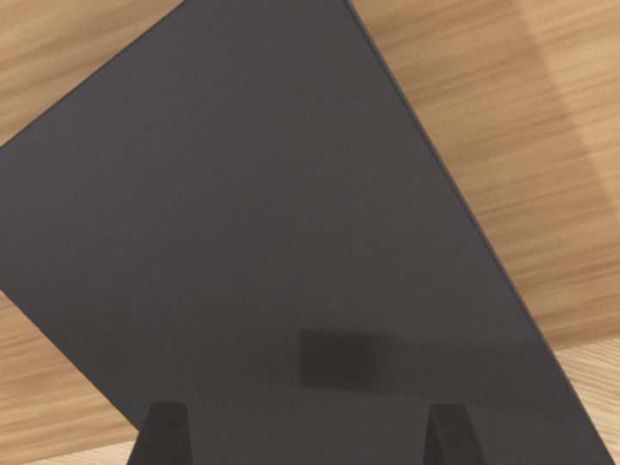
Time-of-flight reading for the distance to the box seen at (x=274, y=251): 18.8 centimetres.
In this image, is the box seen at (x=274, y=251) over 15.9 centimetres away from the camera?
Yes.

